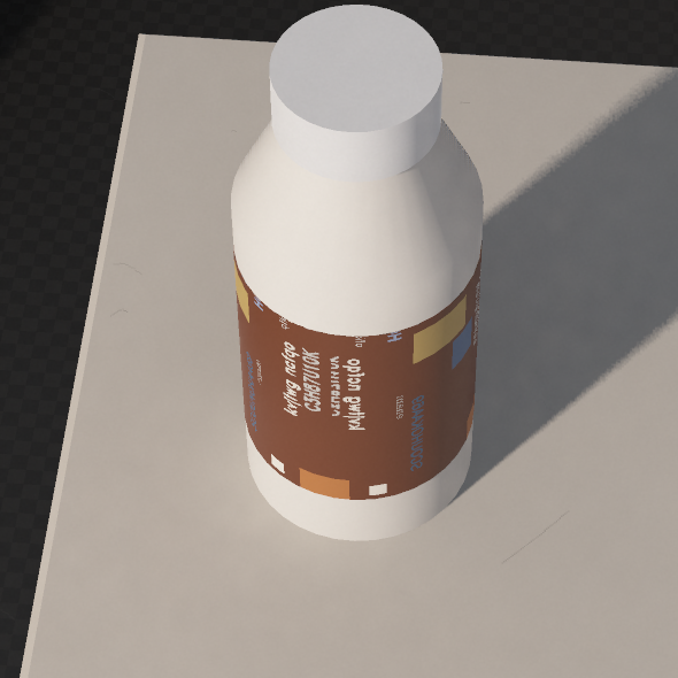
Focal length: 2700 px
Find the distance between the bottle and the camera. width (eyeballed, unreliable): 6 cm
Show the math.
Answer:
Physical size: about 4.5 cm
Endpoints: (235, 272), (479, 272)
Apparent size = 479 - 235 = 244 px
Depth = focal length * physical size / apparent size = 2700 * 4.5 / 244 = 49.8 cm
